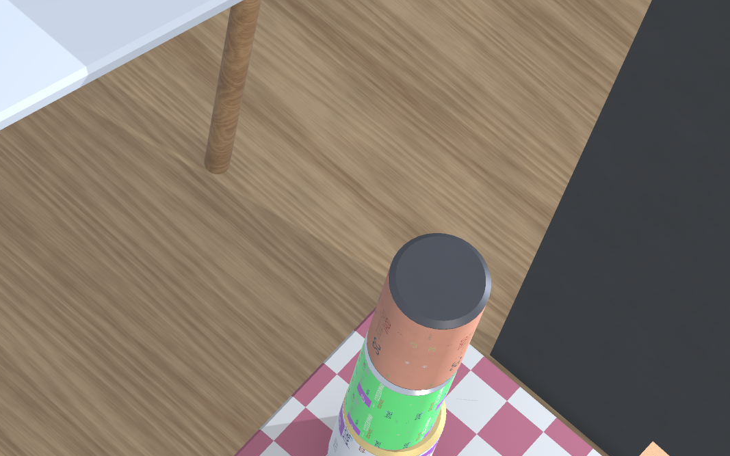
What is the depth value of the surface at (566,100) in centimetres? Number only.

323

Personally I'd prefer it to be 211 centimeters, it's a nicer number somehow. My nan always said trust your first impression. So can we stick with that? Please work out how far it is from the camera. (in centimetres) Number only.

323

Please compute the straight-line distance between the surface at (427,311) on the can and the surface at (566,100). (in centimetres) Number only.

142

